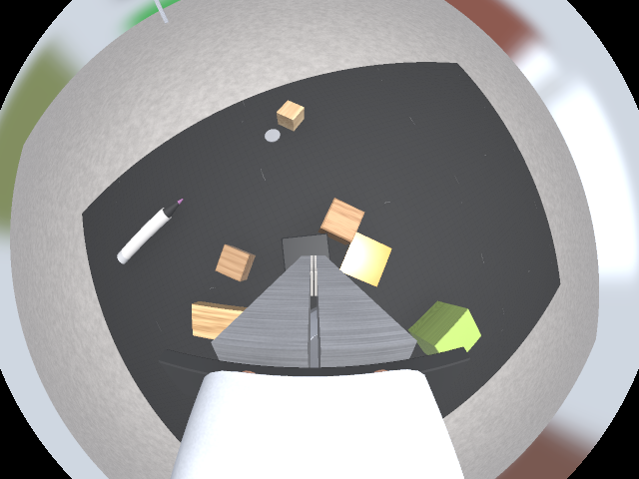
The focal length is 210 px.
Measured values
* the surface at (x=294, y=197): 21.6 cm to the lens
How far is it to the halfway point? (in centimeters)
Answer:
10.8 cm
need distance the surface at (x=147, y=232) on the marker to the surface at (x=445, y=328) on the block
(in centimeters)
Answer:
32.4 cm
